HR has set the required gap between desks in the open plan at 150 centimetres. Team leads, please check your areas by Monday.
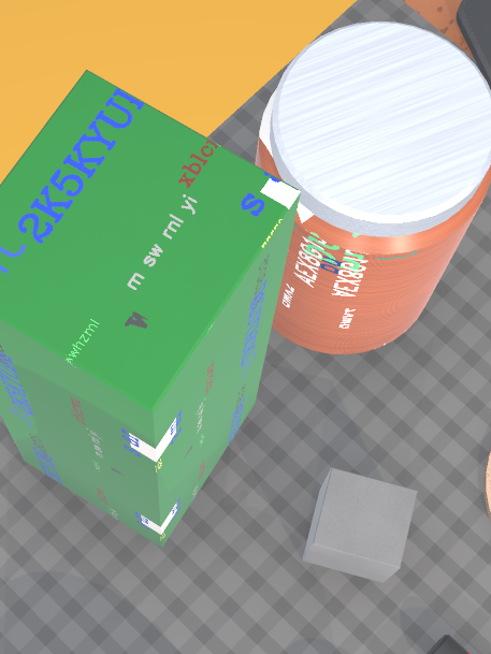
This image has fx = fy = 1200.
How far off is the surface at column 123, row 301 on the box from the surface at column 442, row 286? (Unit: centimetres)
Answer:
around 25.9 cm
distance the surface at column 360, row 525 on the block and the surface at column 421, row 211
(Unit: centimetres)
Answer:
around 12.9 cm
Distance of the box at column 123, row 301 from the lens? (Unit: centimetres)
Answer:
around 31.6 cm
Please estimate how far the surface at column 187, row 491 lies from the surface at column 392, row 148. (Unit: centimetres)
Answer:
around 15.4 cm
